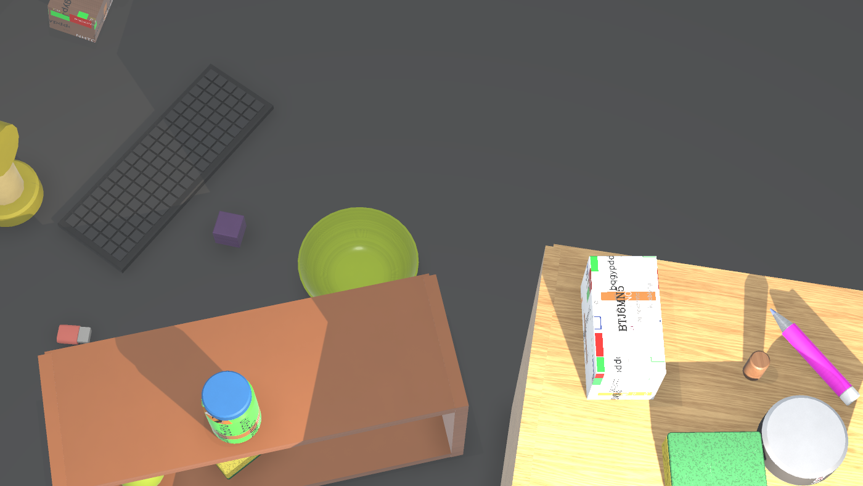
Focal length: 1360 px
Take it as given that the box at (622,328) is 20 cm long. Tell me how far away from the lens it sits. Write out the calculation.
Real span ≈ 20.0 cm (from the question)
Opposite edges: (619, 256), (627, 399)
Apparent span = √((627 − 619)² + (399 − 256)²) = 143 px
Depth = focal length × real span ÷ apparent span = 1360 × 20.0 ÷ 143 = 190.2 cm
